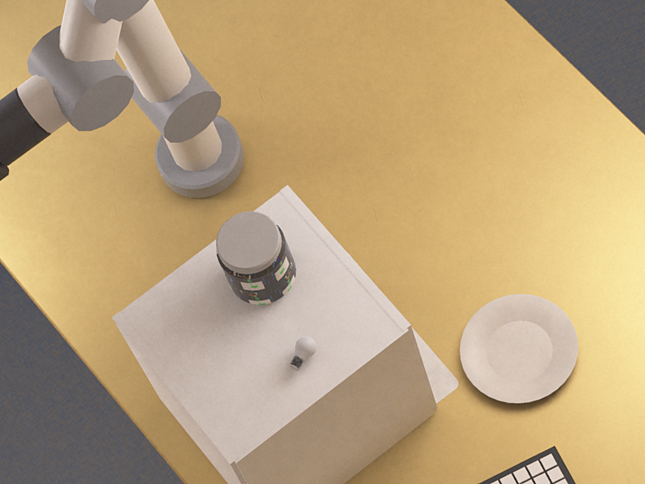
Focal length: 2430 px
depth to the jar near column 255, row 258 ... 2.87 m
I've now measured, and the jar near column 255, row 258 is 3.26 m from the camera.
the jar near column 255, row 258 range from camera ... 3.26 m
